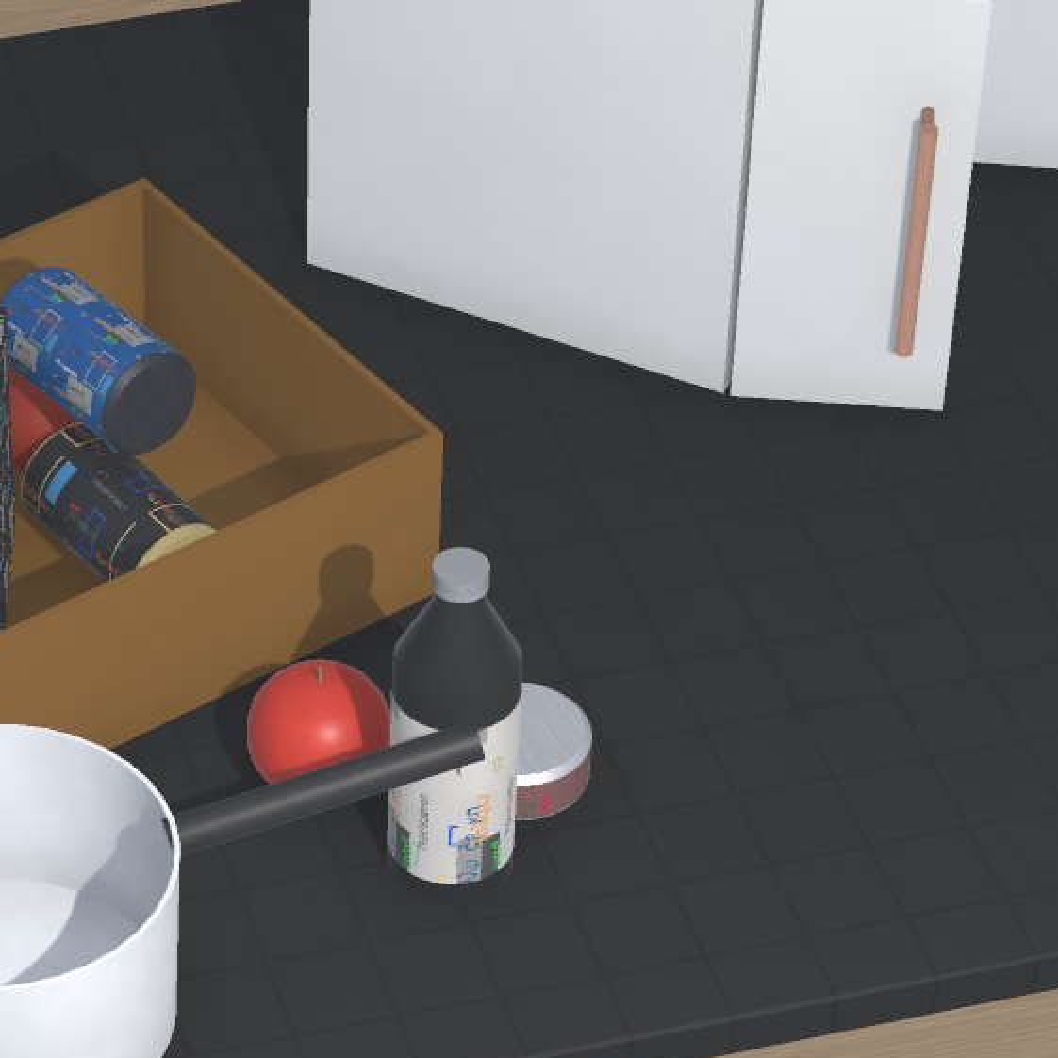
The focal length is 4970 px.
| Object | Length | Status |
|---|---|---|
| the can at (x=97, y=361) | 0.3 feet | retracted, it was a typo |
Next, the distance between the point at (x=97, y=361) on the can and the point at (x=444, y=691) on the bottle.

1.1 feet

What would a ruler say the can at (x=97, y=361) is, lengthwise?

0.4 feet

